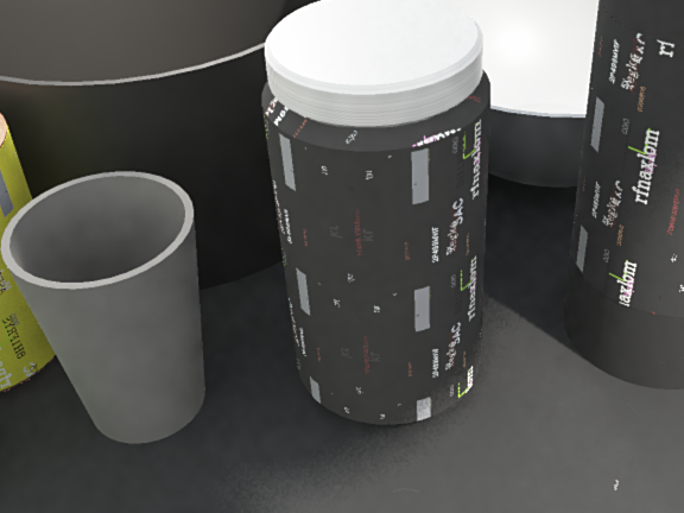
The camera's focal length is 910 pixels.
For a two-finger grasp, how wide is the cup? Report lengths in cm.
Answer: 5.9
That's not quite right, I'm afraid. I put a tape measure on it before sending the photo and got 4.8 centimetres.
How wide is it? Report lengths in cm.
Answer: 4.8
